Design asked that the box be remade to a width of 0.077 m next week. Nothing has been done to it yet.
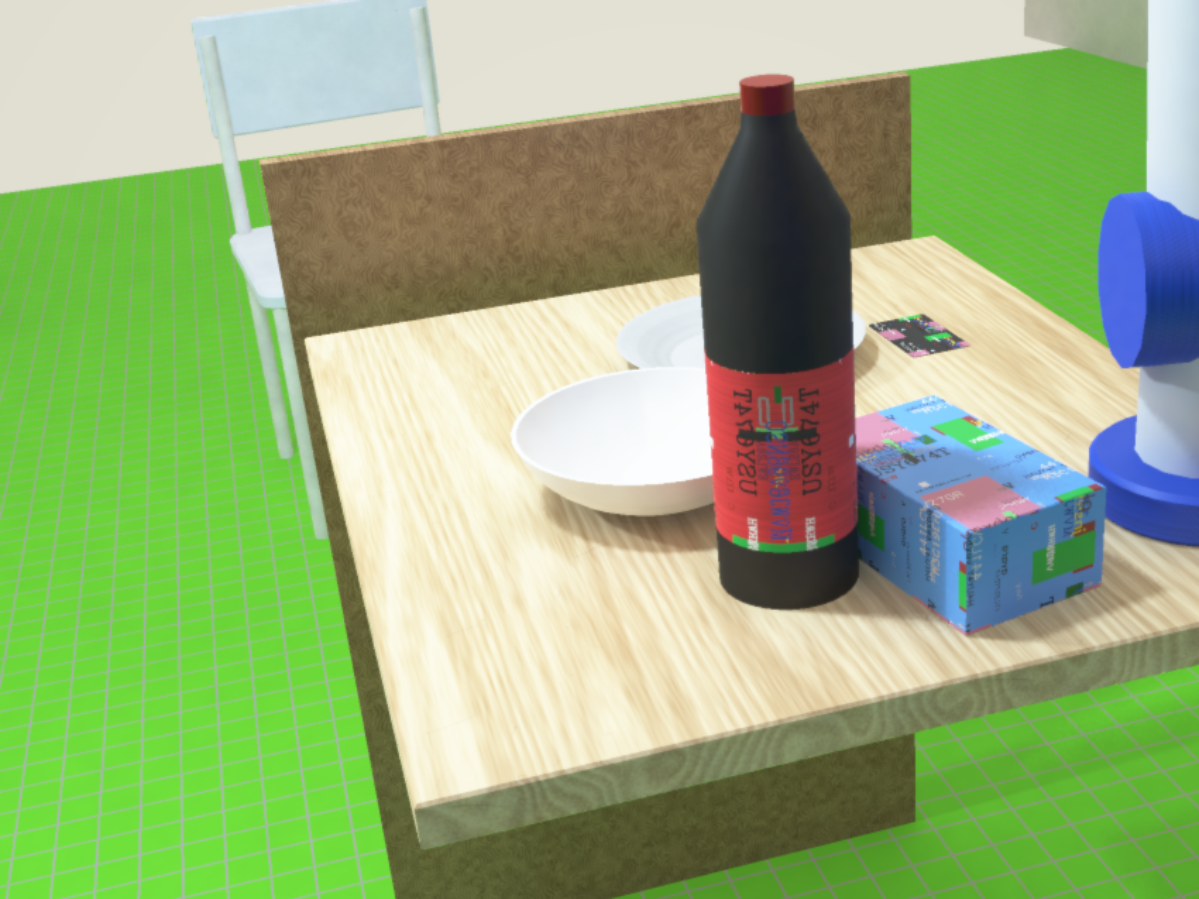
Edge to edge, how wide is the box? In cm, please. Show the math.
Distance from the camera ≈ 96.8 cm
Opposite edges: (857, 465), (1088, 589)
Size in the image = √((1088 − 857)² + (589 − 465)²) = 262 px
Focal length ≈ 1590 px
Physical size = distance from the camera × size in the image / focal length = 96.8 × 262 / 1590 = 16.0 cm
